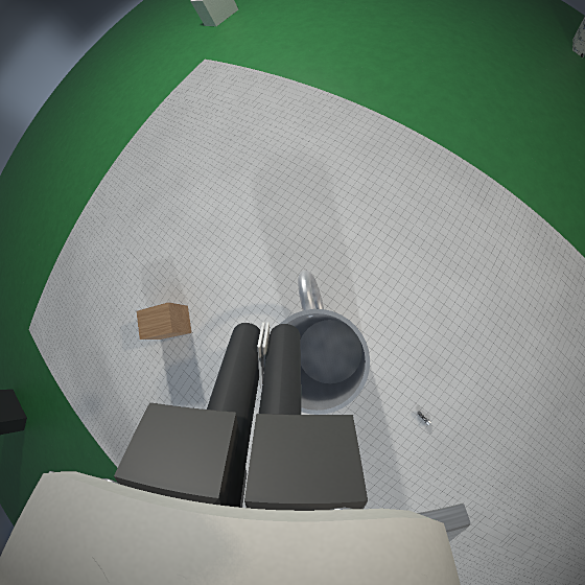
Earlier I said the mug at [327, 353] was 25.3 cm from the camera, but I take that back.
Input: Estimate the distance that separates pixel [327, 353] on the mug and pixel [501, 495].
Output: ~28 cm
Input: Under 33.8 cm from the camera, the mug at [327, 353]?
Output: yes
